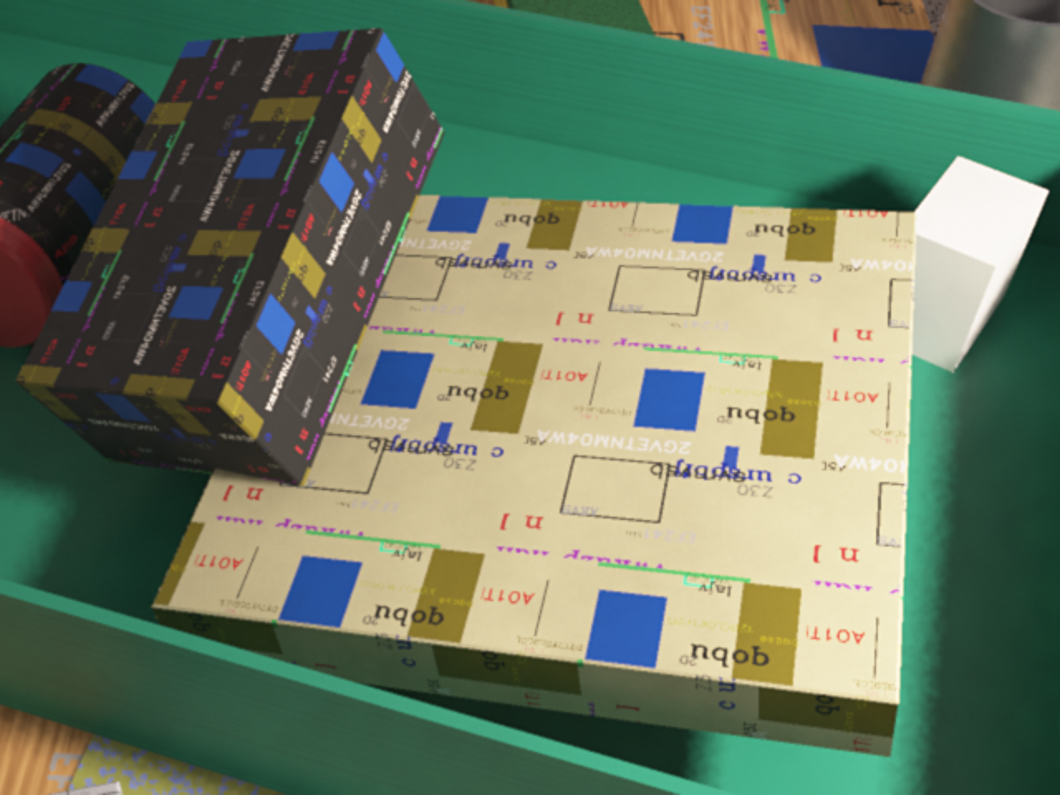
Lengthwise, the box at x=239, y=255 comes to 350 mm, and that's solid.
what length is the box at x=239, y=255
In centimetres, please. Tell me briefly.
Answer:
35 centimetres end to end.
